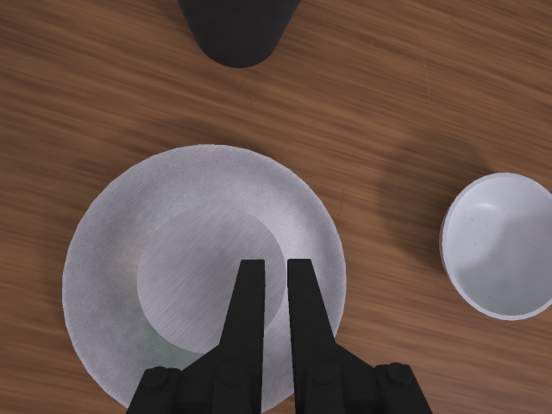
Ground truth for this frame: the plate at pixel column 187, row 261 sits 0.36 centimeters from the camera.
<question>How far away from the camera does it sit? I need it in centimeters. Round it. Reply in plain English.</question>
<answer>0.36 centimeters can't be right. It looks like about 21 centimeters.</answer>
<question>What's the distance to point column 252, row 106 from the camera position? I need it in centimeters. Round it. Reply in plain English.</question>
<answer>23 centimeters or so.</answer>
